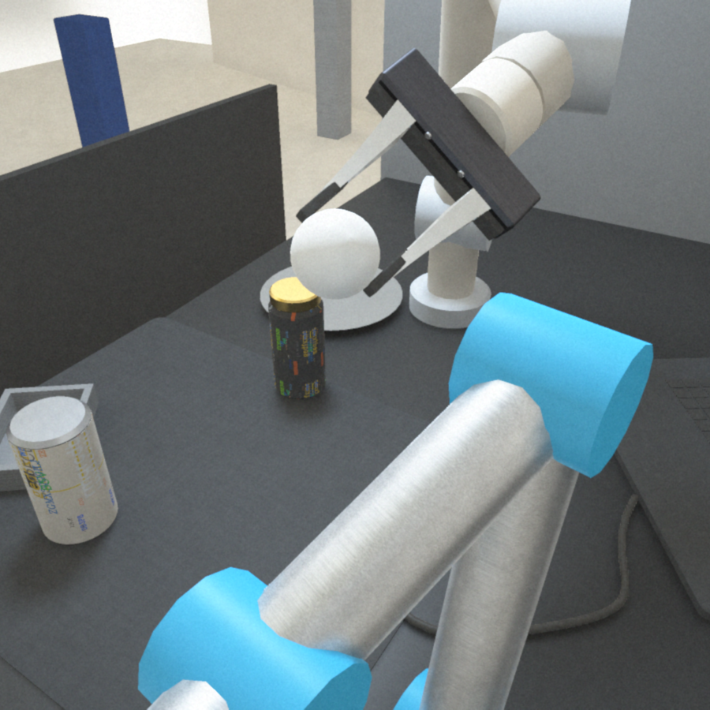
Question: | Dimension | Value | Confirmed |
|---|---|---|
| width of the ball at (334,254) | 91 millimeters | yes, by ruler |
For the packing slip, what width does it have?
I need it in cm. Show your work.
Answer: True size ≈ 9.1 cm, as given
There's nothing to calculate: the width is 9.1 cm.
